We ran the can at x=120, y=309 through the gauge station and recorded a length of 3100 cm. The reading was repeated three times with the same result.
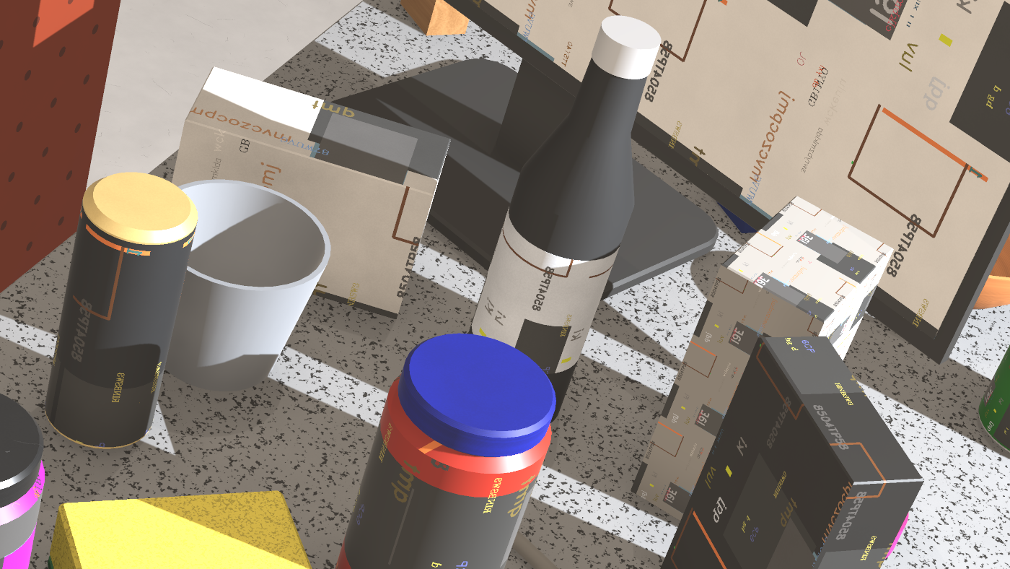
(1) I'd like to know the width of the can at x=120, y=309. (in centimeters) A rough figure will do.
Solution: About 5 cm across.
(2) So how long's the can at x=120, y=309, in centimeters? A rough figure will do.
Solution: About 14 cm, going by the photo. Is 3100 cm a typo?
